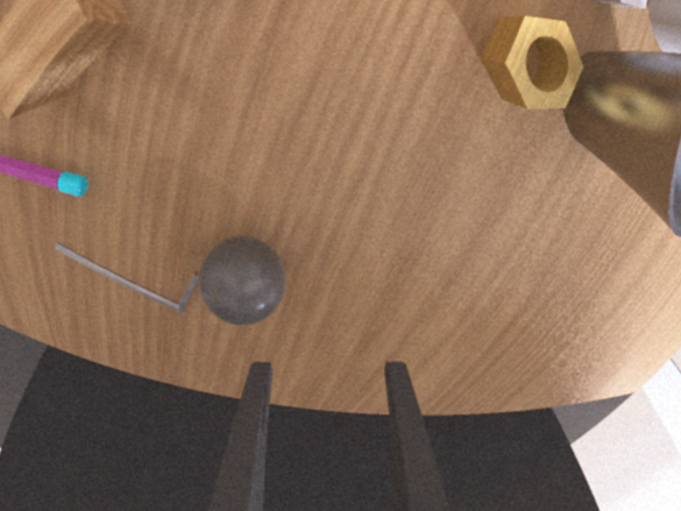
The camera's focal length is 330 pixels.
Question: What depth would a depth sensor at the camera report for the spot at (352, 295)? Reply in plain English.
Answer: Measured from the camera, the spot at (352, 295) is 18.3 cm away.

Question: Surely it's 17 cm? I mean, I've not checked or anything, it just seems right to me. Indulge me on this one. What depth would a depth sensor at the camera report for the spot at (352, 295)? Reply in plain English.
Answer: The spot at (352, 295) has a depth from the camera of 18.3 cm.

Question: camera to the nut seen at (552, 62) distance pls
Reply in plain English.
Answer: The z-distance from the camera to the nut seen at (552, 62) is 10.9 cm.

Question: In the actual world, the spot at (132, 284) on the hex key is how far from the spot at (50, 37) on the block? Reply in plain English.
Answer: The vector from the spot at (132, 284) on the hex key to the spot at (50, 37) on the block has a length of 13.1 cm.

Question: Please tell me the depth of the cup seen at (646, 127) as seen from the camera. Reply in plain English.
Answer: Along the camera's viewing axis, the cup seen at (646, 127) is 7.7 cm out.

